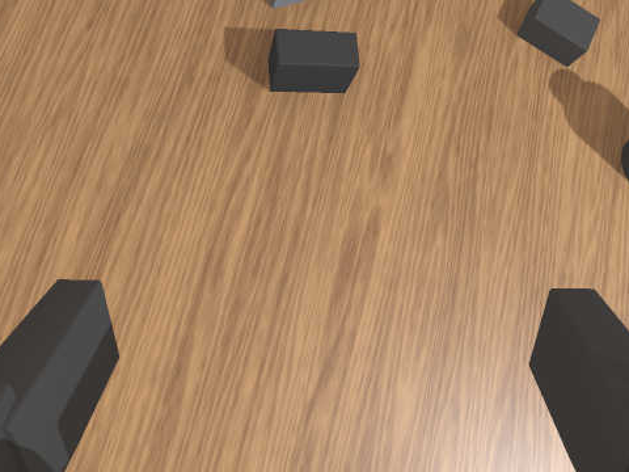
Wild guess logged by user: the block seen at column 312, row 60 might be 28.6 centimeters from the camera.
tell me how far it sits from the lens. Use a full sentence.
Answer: The z-distance from the camera to the block seen at column 312, row 60 is 35.1 centimeters.
